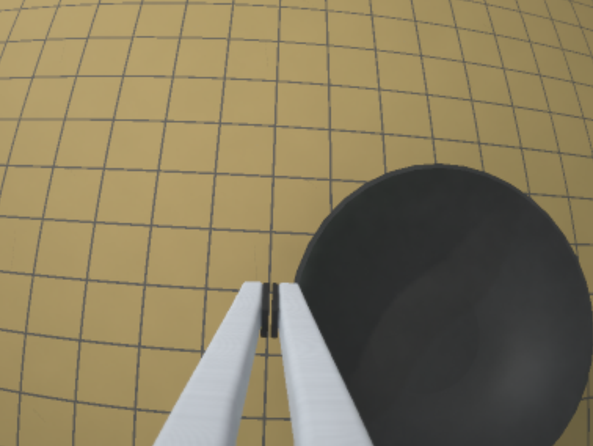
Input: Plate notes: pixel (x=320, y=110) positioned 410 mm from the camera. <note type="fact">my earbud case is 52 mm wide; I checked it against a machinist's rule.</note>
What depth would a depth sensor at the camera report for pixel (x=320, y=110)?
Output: The camera is 410 mm from pixel (x=320, y=110).
